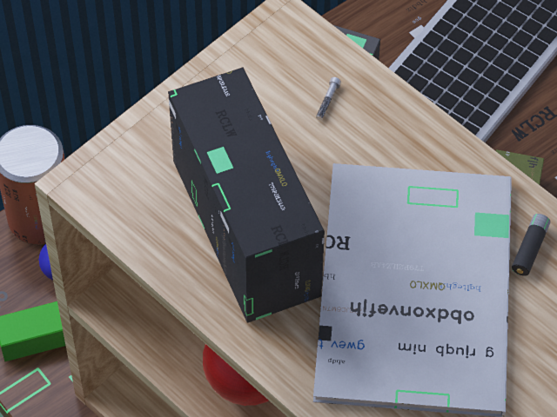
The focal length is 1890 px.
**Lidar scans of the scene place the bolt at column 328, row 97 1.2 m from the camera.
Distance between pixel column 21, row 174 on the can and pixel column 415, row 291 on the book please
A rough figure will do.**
0.4 m

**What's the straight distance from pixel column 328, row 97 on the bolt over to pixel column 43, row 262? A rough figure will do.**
0.3 m

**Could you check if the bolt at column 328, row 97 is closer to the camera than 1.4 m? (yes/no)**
yes

